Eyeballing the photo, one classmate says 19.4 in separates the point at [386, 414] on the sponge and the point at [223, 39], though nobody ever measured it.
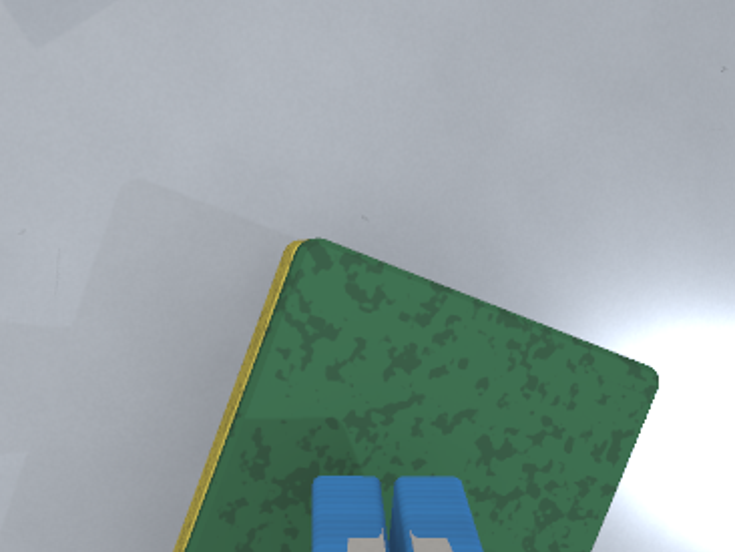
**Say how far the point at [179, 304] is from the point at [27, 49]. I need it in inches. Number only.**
1.9

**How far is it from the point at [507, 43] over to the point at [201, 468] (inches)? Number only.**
3.9

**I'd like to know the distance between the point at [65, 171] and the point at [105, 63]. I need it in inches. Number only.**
0.8

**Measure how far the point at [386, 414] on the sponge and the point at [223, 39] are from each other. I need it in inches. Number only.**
2.7

